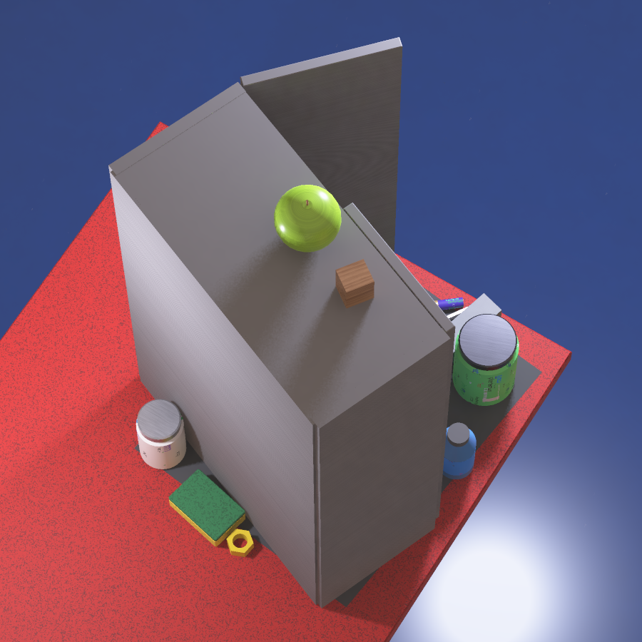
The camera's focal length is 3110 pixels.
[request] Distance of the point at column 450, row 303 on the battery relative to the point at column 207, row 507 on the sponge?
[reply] ~0.46 metres
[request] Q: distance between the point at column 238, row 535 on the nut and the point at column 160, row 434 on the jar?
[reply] The distance is about 0.18 metres.
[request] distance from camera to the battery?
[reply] I'd estimate 4.35 metres.
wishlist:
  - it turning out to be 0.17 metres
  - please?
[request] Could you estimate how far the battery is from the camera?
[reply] The depth is 4.35 metres.
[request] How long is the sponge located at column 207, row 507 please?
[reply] Somewhere around 0.1 metres.
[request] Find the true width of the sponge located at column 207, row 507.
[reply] My estimate is 0.06 metres.
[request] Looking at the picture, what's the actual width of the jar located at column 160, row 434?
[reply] About 0.06 metres across.
